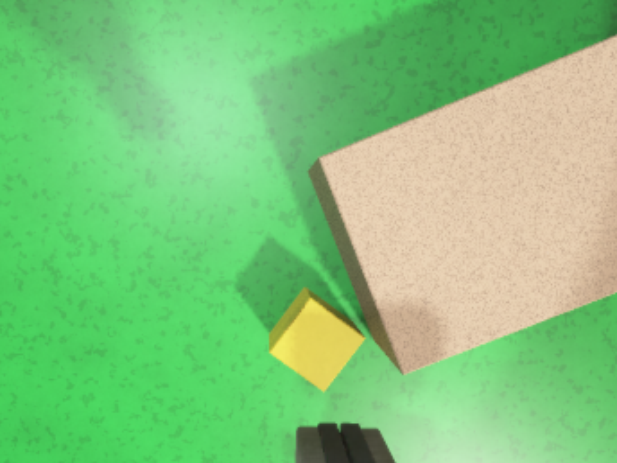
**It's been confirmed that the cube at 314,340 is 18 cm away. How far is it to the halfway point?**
9 cm.

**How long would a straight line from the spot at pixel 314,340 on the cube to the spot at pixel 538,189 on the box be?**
10.4 cm.

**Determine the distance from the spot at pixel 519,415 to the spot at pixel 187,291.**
18 cm.

